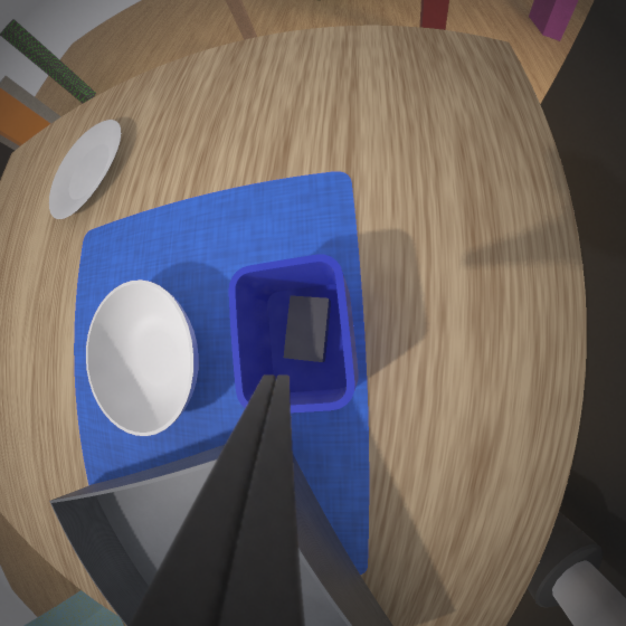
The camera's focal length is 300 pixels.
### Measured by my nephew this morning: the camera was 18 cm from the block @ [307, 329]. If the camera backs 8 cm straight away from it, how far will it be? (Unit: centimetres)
26 cm.

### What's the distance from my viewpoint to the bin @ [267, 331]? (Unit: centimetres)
Roughly 19.3 cm.

